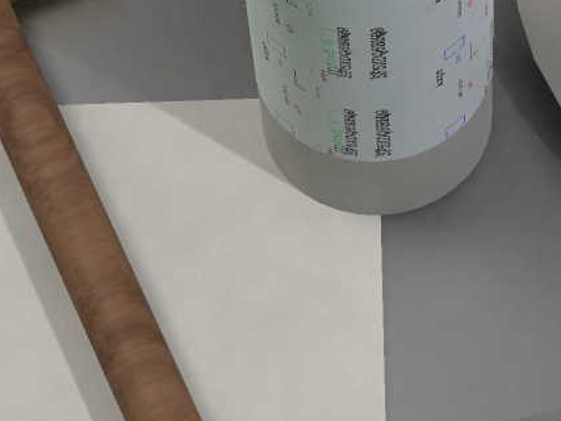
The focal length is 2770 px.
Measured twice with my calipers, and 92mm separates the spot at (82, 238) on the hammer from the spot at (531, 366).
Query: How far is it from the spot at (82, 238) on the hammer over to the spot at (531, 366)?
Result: 92mm.
